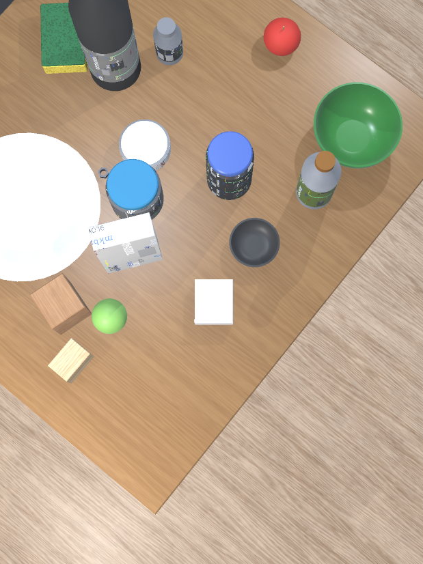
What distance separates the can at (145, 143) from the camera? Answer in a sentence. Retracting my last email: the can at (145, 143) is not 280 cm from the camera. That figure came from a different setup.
The distance between the lens and the can at (145, 143) is 155 cm.
